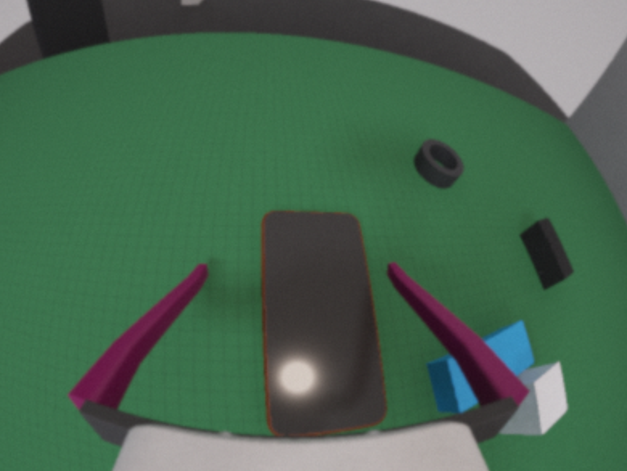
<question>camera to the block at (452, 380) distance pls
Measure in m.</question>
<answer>0.135</answer>
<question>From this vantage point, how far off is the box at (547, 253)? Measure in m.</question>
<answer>0.205</answer>
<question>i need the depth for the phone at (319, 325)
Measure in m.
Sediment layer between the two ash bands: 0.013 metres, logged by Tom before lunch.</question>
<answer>0.153</answer>
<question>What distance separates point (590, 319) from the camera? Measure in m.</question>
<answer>0.208</answer>
